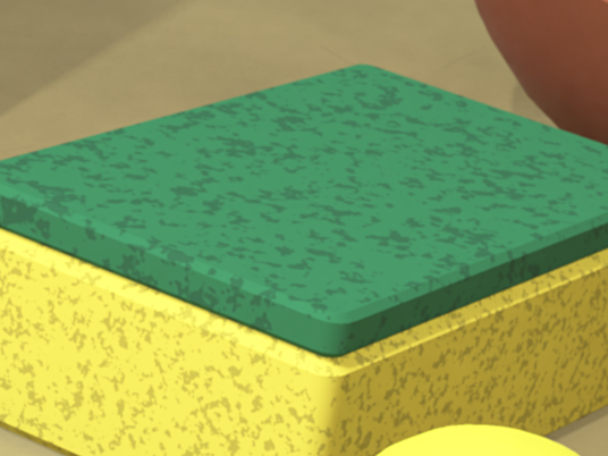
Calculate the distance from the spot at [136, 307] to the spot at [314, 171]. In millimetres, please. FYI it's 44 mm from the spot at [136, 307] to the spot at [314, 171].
44 mm
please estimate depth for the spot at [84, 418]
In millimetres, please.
393 mm
